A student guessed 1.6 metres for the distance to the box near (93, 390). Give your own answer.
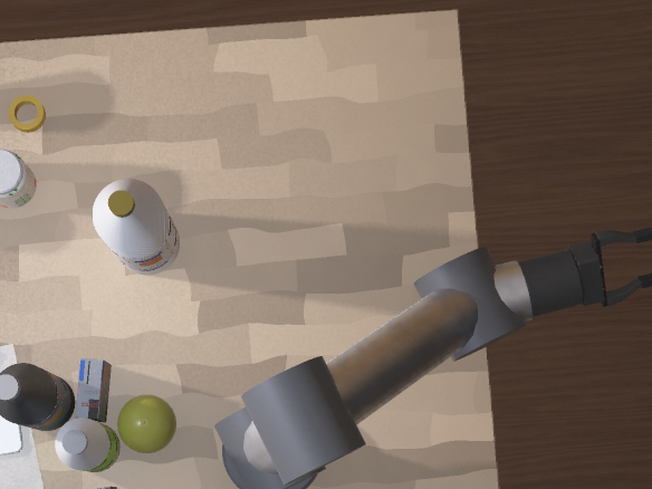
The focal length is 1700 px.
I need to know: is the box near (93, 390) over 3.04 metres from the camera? No
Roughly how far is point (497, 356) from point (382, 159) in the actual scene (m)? 0.82 metres
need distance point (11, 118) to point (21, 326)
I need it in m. 0.28 metres
